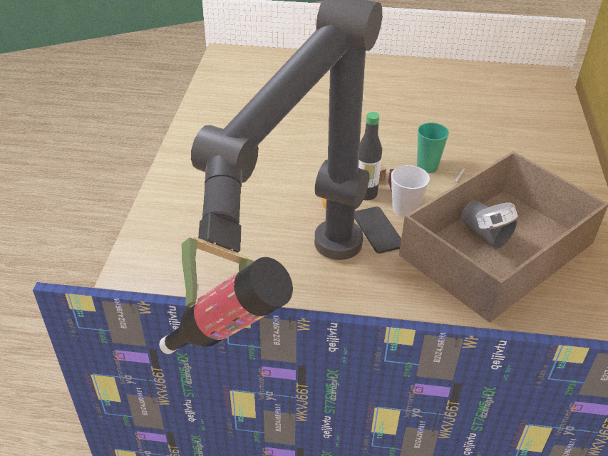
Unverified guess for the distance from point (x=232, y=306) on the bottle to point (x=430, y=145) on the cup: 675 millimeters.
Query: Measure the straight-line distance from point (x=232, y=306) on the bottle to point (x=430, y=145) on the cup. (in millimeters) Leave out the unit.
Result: 928
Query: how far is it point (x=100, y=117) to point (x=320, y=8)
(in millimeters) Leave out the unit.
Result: 2342
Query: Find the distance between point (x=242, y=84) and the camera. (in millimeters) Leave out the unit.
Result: 2154
